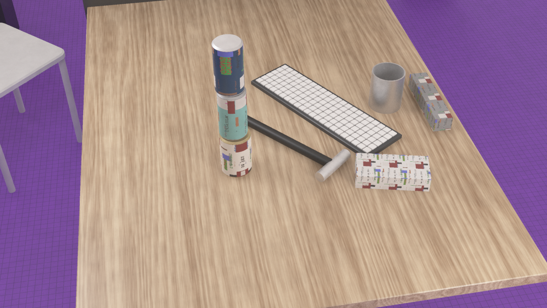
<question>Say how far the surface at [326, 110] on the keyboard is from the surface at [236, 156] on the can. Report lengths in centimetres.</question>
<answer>33 cm</answer>
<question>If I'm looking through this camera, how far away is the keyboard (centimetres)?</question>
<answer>184 cm</answer>
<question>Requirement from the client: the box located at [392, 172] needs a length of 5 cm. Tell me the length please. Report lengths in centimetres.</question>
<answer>17 cm</answer>
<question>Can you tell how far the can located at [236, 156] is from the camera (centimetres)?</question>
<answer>162 cm</answer>
